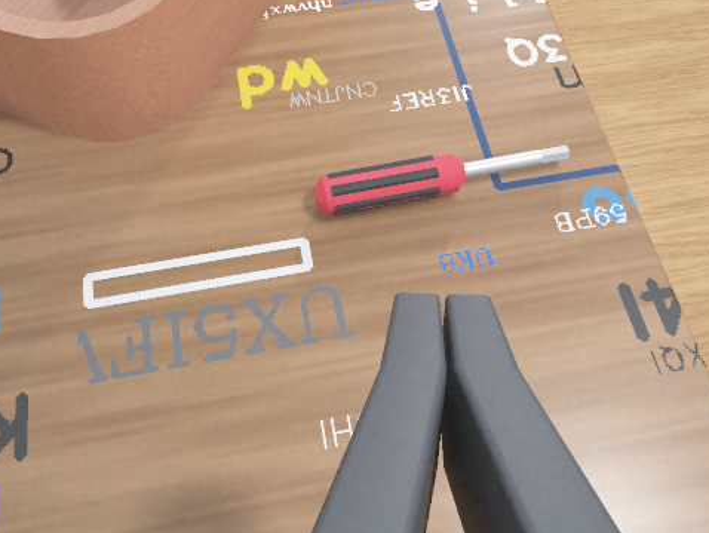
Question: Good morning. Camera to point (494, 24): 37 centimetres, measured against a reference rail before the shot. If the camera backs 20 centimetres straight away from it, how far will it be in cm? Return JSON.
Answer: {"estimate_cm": 57}

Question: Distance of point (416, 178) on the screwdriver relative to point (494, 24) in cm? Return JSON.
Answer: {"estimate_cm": 11.8}

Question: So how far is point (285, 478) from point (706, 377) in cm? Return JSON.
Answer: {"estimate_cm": 16.8}

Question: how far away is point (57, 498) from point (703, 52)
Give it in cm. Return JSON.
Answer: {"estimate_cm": 161.4}

